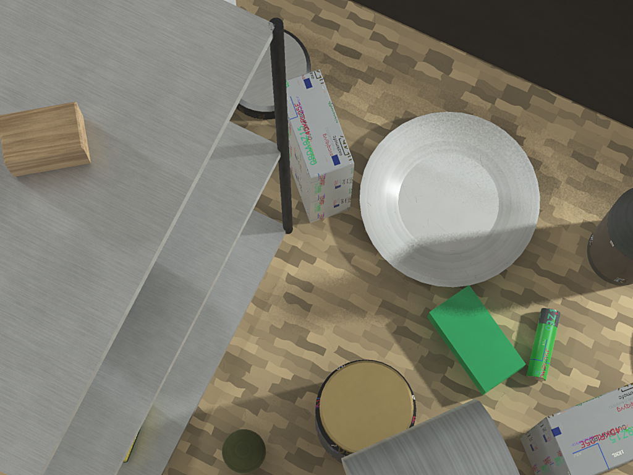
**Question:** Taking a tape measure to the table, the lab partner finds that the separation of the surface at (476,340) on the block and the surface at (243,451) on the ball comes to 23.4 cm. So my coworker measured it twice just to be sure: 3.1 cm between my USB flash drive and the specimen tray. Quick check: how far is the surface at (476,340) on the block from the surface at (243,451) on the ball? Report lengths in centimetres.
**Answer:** 23.4 cm

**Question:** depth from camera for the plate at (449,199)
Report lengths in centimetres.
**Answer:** 156.8 cm

